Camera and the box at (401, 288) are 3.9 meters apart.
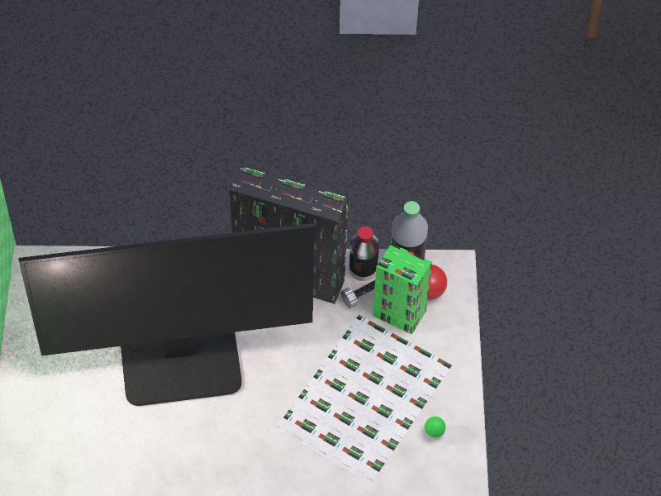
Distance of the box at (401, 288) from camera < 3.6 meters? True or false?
False
